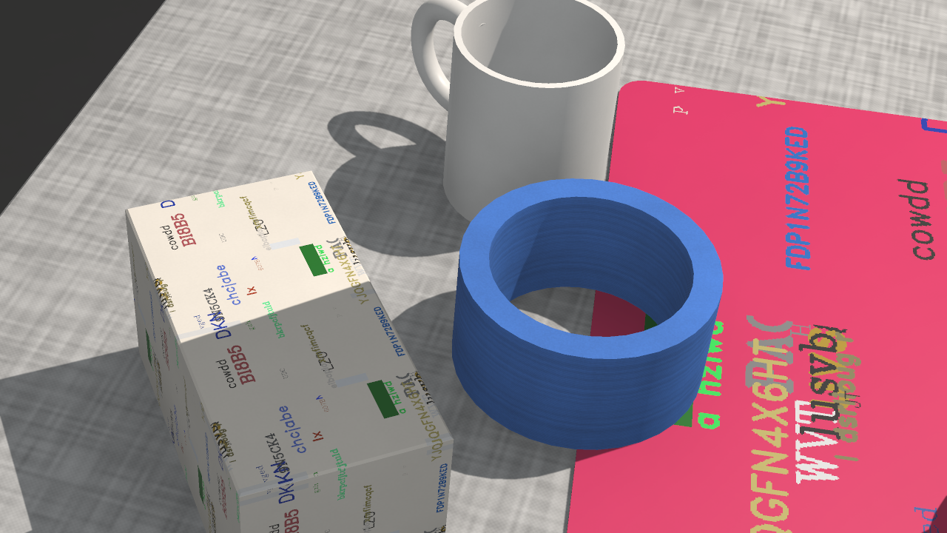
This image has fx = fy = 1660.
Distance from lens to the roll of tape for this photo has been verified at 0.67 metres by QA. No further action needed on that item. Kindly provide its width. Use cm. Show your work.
Depth ≈ 67.0 cm (from the question)
Opposite edges: (455, 294), (712, 334)
Size in the image = sqrt((712 - 455)^2 + (334 - 294)^2) = 260 px
Actual size = depth * size in the image / focal length = 67.0 * 260 / 1660 = 10.5 cm
